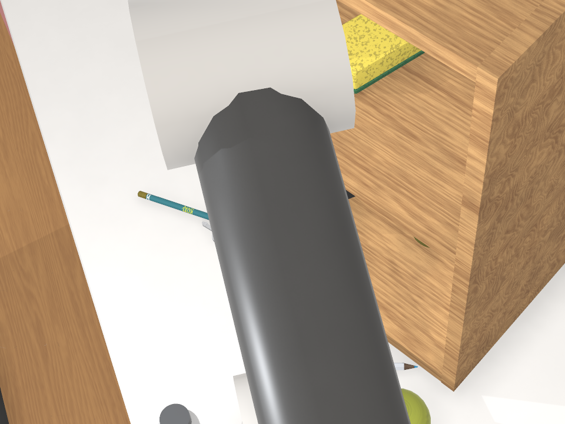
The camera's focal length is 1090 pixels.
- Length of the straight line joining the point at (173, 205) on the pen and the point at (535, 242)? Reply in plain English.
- Between the point at (173, 205) on the pen and the point at (535, 242), the distance is 17.6 inches.
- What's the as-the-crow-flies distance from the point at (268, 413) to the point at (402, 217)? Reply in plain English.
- From the point at (268, 413) to the point at (402, 217) it is 19 inches.
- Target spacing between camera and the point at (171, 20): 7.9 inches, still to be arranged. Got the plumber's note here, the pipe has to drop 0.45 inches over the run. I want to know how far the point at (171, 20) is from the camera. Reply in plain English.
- The point at (171, 20) has a depth from the camera of 21 inches.
